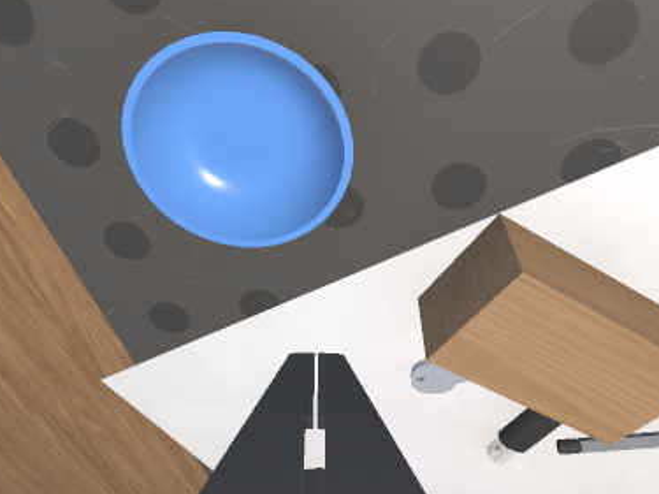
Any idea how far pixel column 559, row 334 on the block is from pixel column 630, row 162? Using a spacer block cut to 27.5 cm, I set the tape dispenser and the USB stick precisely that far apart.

6.9 cm

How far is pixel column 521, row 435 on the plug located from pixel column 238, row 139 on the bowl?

21.7 cm

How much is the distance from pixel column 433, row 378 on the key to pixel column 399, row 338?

3.2 cm

